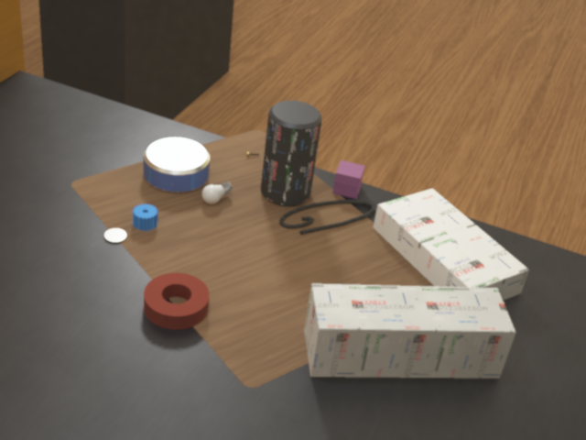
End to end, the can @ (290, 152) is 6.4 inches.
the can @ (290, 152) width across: 3.1 inches.
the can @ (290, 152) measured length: 6.4 inches.
